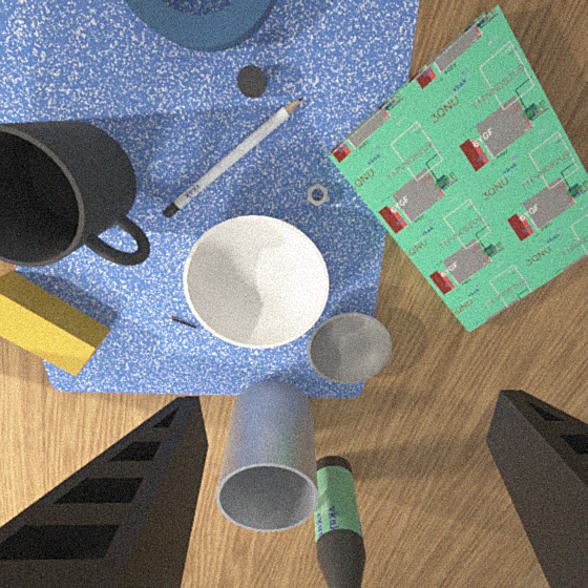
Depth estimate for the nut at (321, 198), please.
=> around 12.4 inches
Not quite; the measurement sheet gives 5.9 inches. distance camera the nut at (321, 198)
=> 5.9 inches
